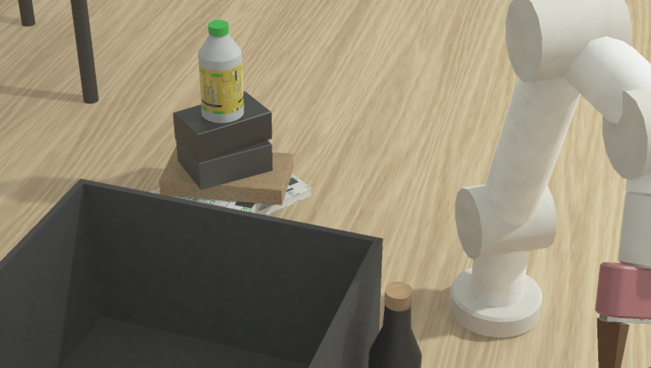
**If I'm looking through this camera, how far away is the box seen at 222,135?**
About 1.66m.

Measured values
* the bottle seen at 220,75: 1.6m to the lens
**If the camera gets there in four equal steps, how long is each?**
0.4m.

